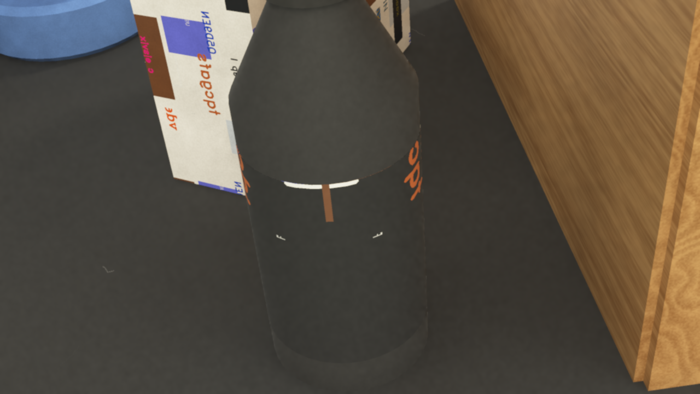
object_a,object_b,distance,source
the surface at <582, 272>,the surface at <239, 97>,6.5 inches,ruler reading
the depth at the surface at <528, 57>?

15.7 inches

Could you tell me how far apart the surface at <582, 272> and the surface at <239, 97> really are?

6.5 inches

